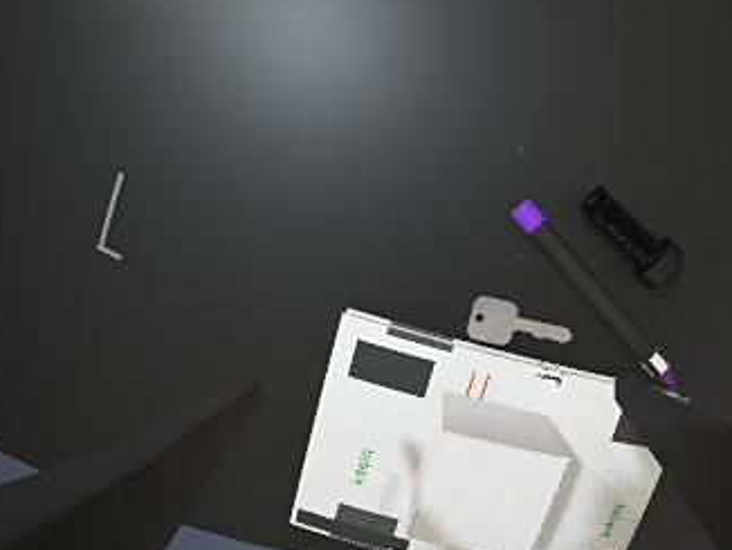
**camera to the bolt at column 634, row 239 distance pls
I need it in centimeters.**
It's 22.9 centimetres away.

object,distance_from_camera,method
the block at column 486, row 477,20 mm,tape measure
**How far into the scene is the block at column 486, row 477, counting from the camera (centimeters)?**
20 mm can't be right. It looks like about 20.2 centimetres.

